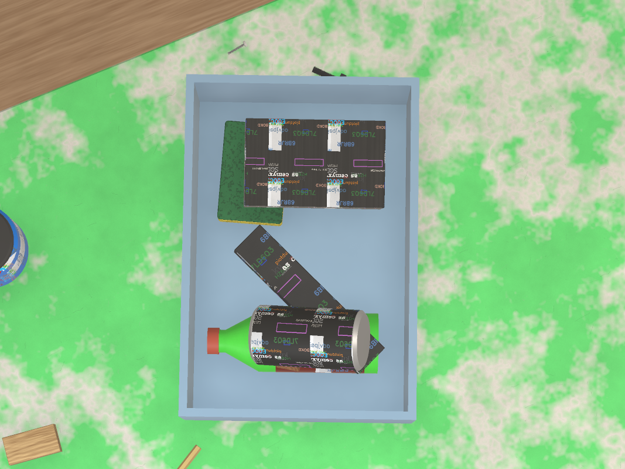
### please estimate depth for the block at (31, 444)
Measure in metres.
2.39 m

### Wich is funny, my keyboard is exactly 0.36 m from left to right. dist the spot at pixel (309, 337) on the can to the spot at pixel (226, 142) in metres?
0.29 m

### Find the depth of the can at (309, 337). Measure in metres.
2.27 m

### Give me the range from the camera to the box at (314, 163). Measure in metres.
2.36 m

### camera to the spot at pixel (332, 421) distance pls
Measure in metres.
2.4 m

